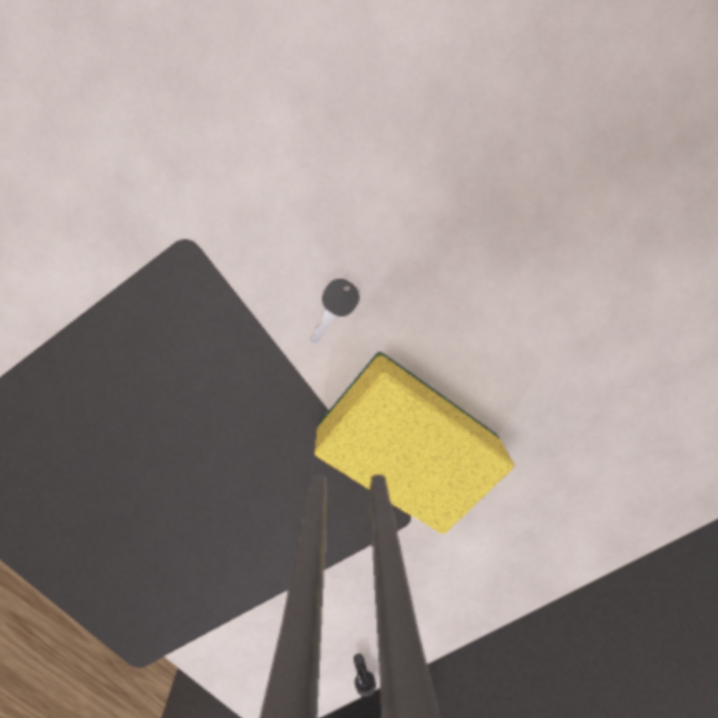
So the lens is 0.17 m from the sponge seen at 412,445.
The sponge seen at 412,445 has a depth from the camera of 0.17 m.
